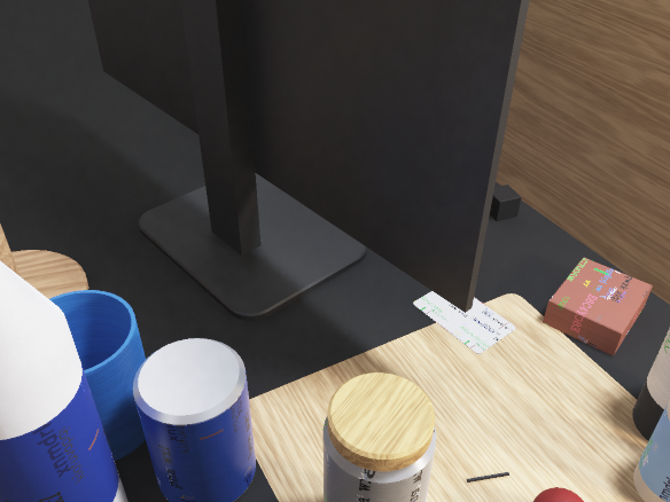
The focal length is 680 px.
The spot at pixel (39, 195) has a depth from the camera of 80.2 cm.
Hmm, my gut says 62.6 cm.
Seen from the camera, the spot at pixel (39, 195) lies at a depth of 80.2 cm.
